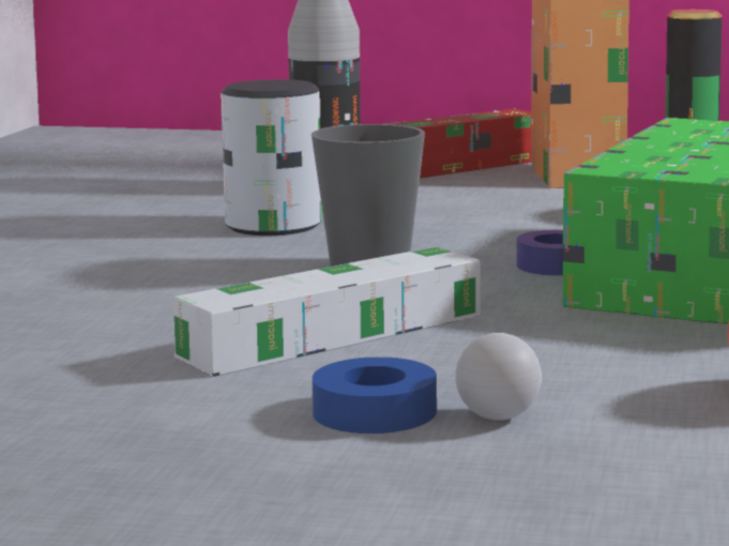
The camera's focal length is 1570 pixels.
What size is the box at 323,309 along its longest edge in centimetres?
~19 cm
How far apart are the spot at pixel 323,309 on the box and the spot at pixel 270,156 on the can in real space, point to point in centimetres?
~30 cm
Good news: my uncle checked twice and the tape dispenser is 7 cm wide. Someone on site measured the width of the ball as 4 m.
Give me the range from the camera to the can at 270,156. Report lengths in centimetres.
~116 cm
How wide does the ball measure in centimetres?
It looks closer to 4 cm, so I'd double-check that 4 m.
